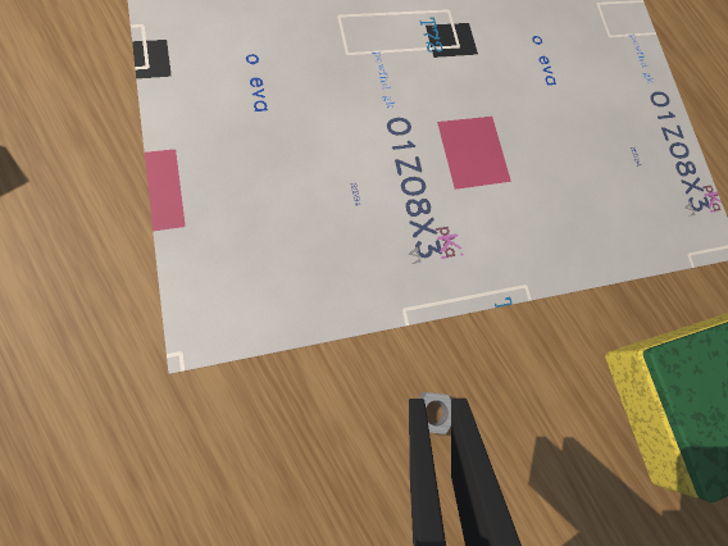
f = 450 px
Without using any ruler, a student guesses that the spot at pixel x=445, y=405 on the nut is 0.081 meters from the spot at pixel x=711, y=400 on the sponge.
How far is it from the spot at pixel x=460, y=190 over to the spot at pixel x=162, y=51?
approximately 0.161 meters

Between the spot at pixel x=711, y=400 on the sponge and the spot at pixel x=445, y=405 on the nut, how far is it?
approximately 0.111 meters

